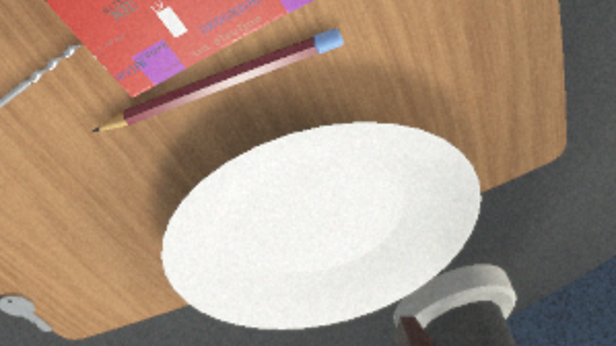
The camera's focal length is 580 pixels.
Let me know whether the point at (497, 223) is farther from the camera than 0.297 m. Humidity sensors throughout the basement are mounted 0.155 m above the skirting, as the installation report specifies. Yep
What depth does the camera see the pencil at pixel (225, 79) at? 0.224 m
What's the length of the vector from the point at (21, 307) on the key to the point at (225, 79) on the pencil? 0.208 m
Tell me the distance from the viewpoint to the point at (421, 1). 0.224 m
